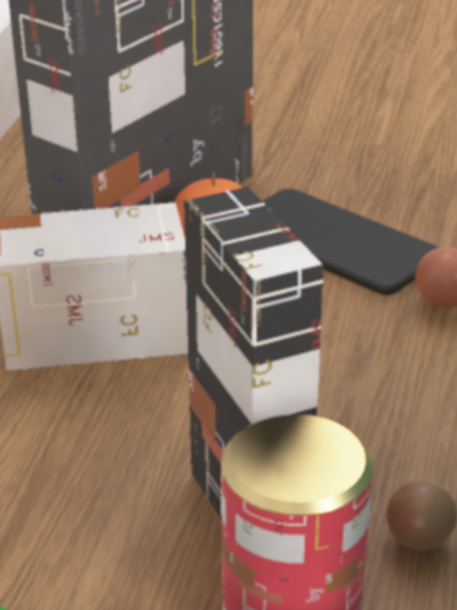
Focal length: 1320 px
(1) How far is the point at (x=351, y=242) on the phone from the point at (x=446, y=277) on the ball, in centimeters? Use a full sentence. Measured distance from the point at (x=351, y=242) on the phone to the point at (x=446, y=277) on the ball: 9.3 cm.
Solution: A string stretched from the point at (x=351, y=242) on the phone to the point at (x=446, y=277) on the ball would measure 9.3 cm.
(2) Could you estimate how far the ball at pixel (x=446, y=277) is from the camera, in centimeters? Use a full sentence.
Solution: The camera is separated from the ball at pixel (x=446, y=277) by 78.9 cm.
